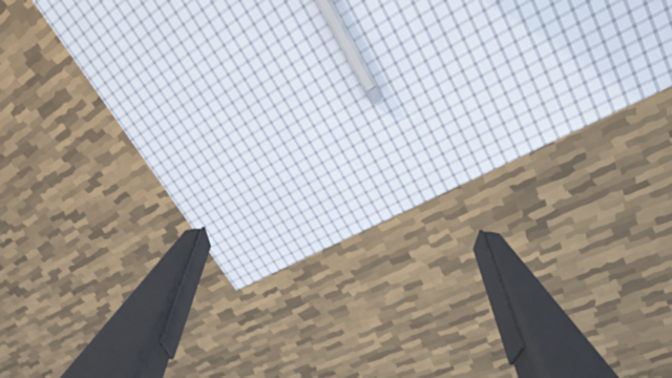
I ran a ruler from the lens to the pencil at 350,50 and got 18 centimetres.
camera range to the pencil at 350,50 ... 18 centimetres
